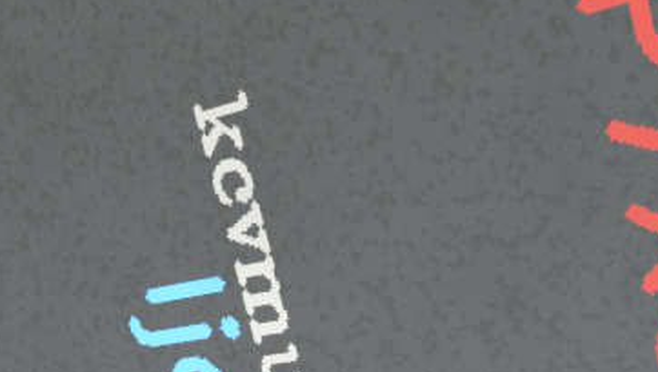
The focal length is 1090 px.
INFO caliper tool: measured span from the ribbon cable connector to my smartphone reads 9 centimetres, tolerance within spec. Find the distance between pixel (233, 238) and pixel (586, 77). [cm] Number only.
10
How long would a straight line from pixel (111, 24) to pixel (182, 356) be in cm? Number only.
8
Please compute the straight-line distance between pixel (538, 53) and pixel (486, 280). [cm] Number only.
5
